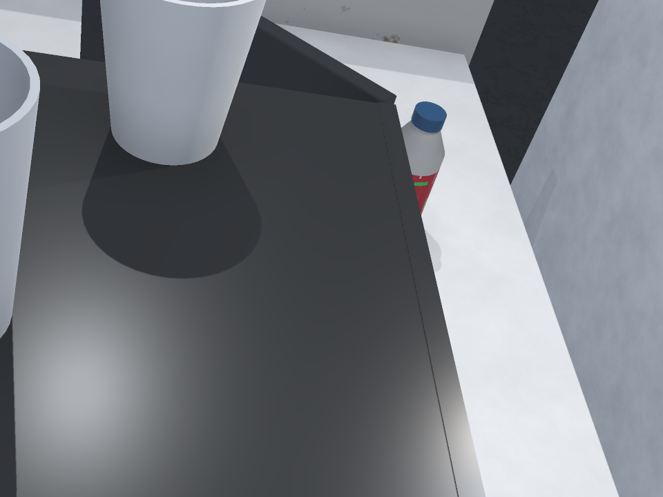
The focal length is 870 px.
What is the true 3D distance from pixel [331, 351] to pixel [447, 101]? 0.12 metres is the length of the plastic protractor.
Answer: 0.74 metres
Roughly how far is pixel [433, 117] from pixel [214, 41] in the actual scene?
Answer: 0.425 metres
